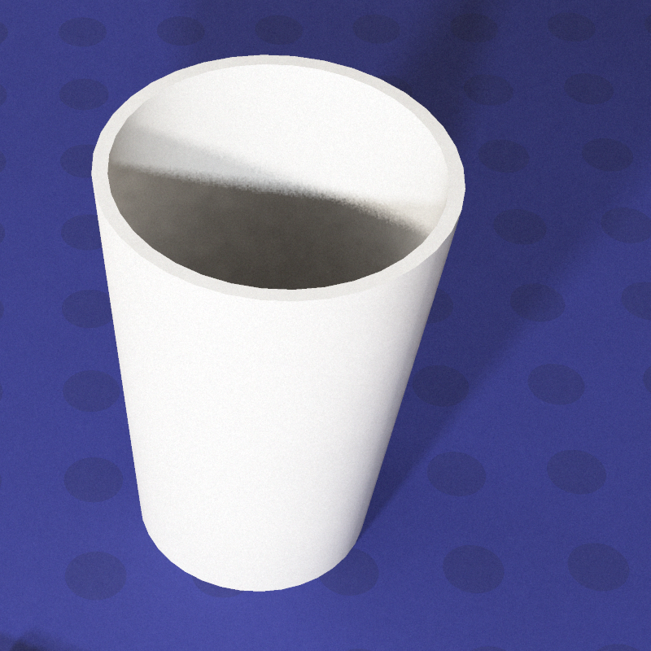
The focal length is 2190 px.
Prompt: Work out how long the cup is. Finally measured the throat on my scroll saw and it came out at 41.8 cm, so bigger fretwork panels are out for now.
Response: About 10.9 cm, I think.

